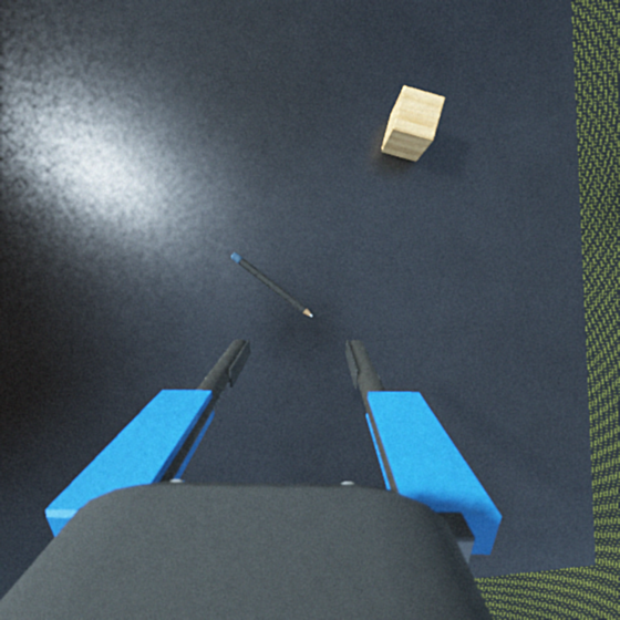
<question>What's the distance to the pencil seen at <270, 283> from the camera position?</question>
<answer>Approximately 231 mm</answer>
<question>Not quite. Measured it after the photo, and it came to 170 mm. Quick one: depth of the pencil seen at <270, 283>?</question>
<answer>170 mm</answer>
